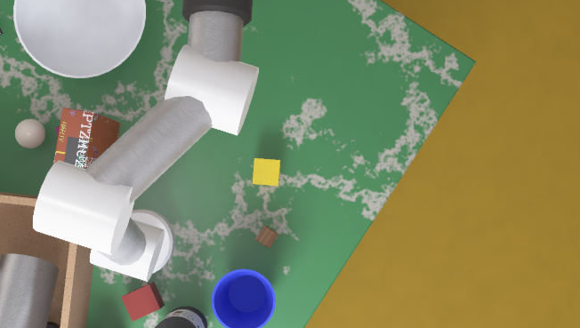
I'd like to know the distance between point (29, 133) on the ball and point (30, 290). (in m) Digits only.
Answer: 0.21
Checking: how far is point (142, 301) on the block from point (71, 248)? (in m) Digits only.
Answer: 0.13
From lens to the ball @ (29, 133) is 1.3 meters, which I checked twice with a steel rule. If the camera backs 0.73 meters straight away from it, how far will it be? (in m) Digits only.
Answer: 2.03
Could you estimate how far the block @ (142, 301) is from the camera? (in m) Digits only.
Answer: 1.29
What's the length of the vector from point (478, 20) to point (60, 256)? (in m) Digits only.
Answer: 0.97
